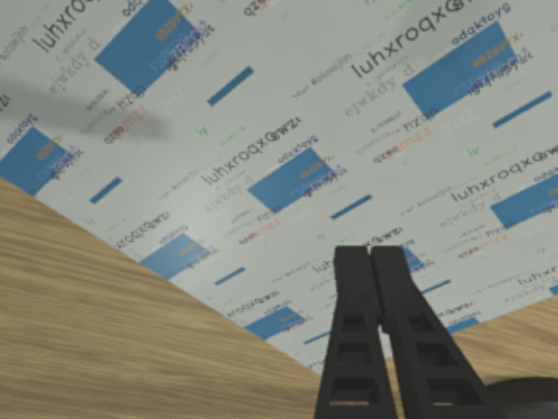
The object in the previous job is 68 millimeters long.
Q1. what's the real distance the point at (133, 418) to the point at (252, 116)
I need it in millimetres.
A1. Around 299 millimeters.

